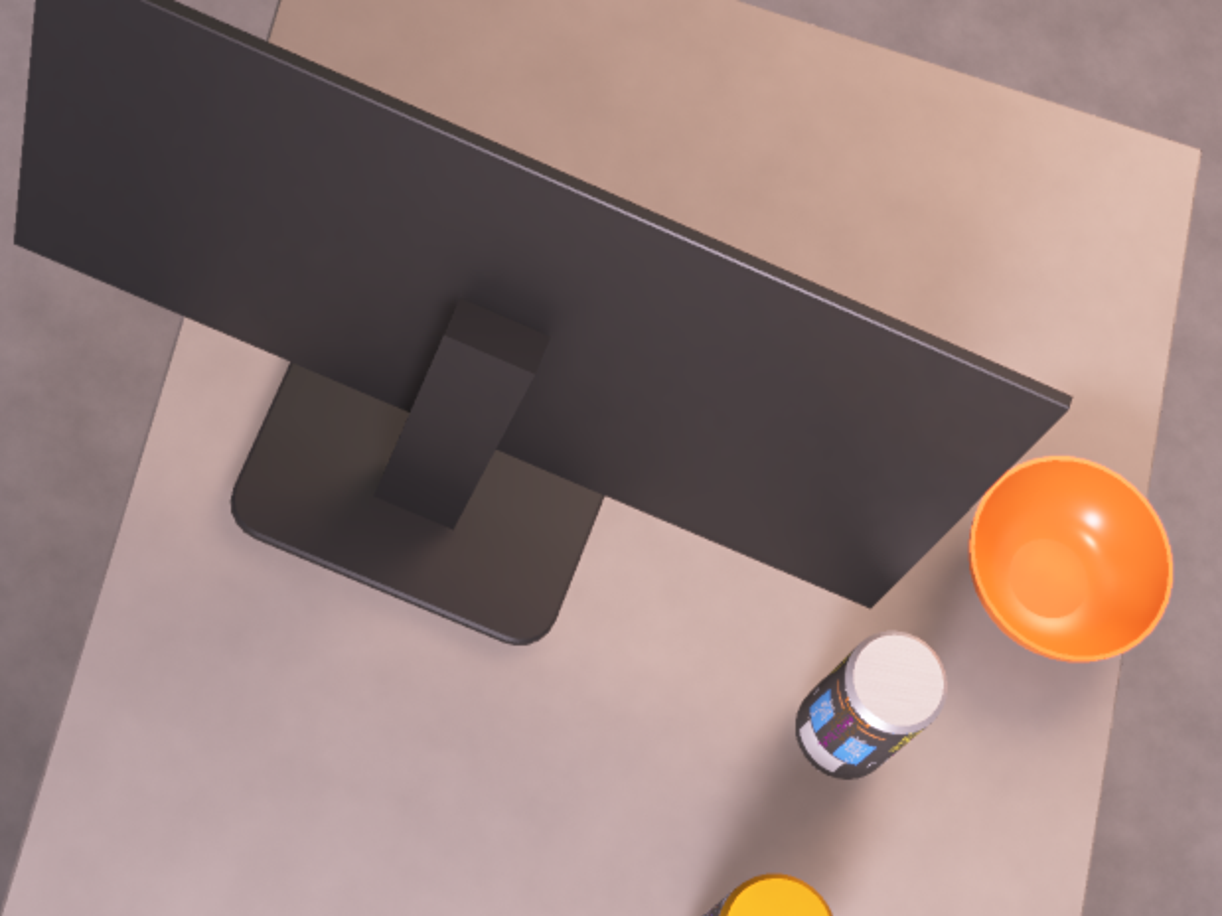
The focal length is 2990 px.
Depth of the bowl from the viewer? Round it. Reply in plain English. Around 2 metres.
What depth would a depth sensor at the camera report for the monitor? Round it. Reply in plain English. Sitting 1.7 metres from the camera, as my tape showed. It's 1.7 metres away.
